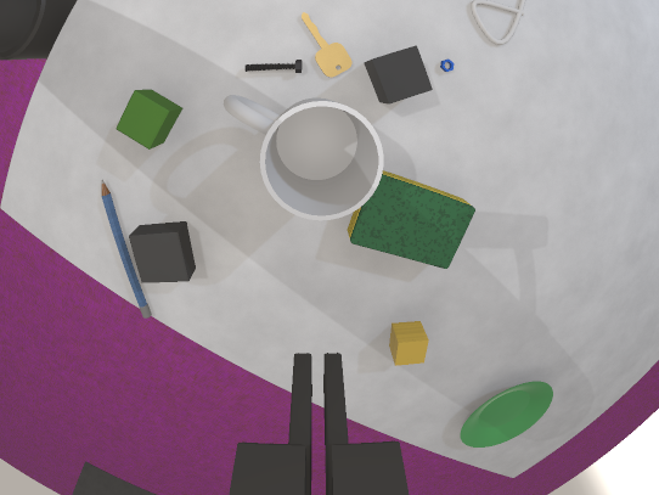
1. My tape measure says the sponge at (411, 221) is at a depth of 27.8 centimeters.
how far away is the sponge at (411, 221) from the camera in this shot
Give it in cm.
27.8 cm
